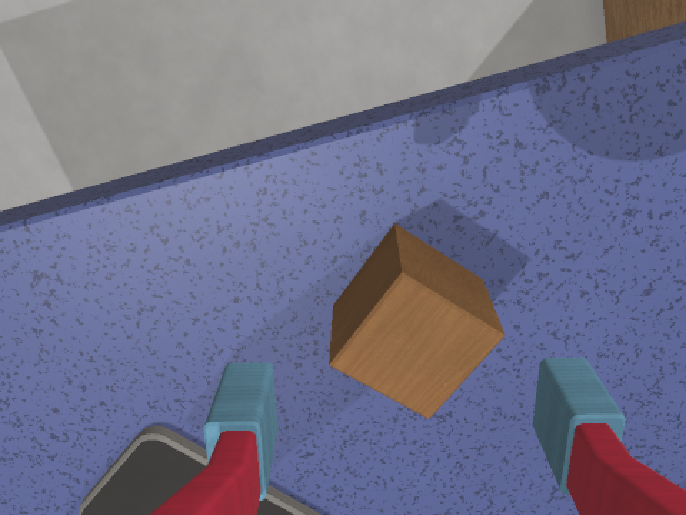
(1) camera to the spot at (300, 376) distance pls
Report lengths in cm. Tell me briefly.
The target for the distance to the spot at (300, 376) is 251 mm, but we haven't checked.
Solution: Roughly 26.5cm.
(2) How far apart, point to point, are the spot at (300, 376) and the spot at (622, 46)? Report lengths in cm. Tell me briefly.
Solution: roughly 18.3cm
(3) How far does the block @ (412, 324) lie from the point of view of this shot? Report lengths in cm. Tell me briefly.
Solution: Depth: 20.2cm.
